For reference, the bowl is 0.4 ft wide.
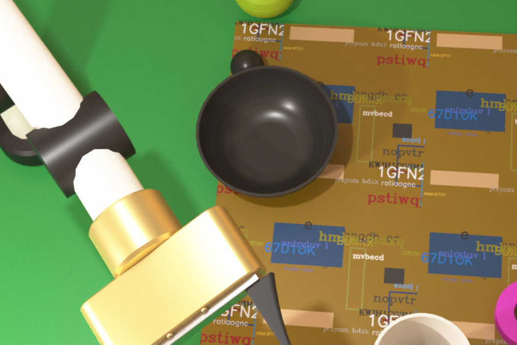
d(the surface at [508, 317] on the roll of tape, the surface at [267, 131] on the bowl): 0.9 ft
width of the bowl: 0.4 ft
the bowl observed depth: 4.1 ft
